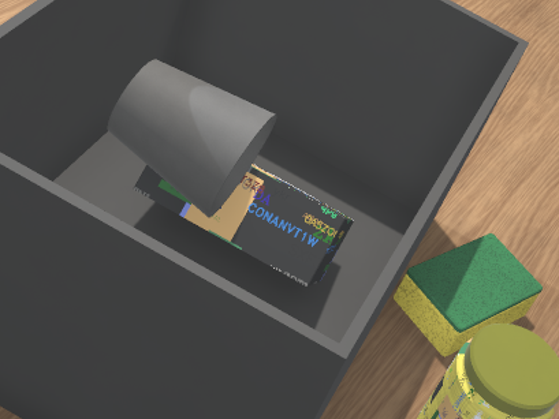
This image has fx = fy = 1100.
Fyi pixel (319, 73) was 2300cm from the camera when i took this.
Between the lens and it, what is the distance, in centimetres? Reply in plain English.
That 2300cm doesn't fit this picture. I'd estimate 100.1cm.

